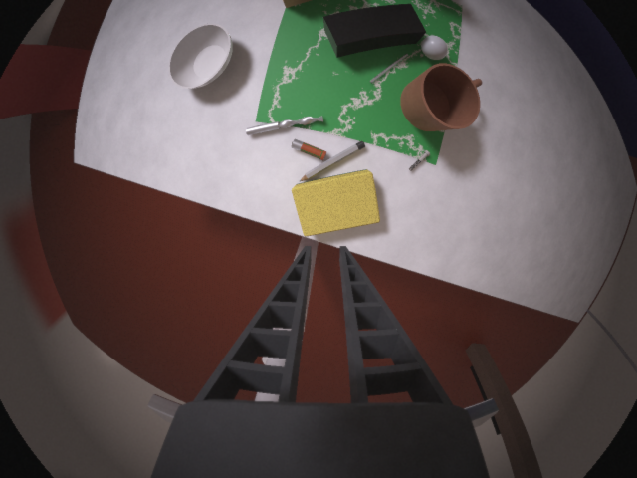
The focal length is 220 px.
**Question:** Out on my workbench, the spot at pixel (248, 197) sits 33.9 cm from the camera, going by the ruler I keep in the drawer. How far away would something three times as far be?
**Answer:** 101.7 cm

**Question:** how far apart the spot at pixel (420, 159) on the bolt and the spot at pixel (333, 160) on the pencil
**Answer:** 12.9 cm

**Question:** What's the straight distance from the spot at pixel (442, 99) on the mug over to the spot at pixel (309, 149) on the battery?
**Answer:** 22 cm

